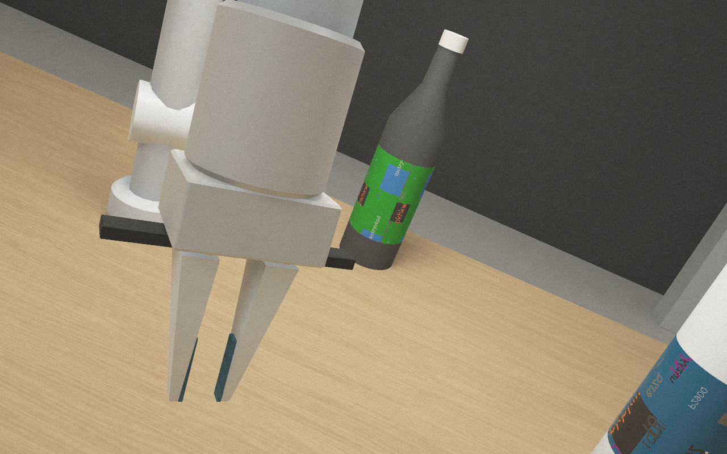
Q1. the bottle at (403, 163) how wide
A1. Roughly 73 mm.

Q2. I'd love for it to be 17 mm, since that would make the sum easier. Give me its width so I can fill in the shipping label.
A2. 73 mm

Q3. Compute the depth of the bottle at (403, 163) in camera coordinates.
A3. 686 mm.

